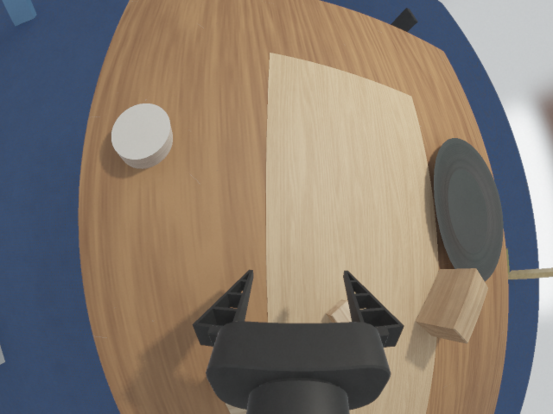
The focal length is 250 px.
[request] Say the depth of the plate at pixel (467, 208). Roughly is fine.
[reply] Approximately 31 cm.
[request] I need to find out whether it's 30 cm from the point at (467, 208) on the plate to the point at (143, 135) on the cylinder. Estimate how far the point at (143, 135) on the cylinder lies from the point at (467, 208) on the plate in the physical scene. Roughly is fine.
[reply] Approximately 44 cm.
